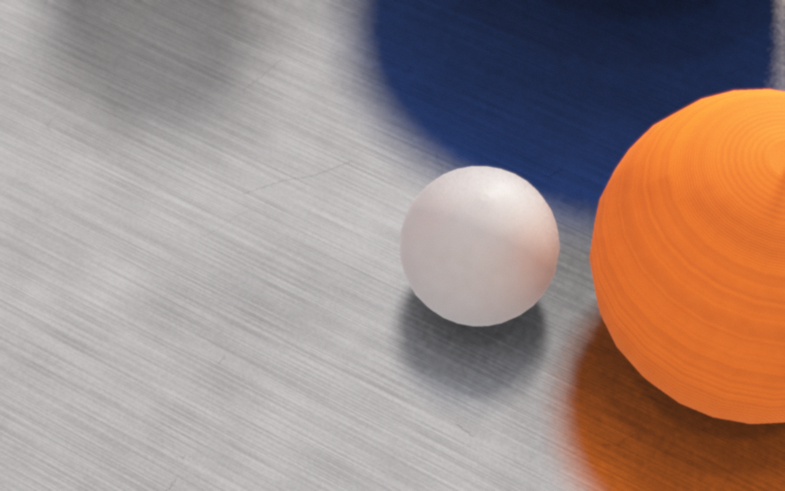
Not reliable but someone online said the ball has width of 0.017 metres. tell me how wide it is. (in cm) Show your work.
Depth: about 38.7 cm
Endpoints: (400, 246), (559, 246)
Span in pixels = 559 - 400 = 159 px
Focal length: about 1580 px
True span = depth * span in pixels / focal length = 38.7 * 159 / 1580 = 3.9 cm
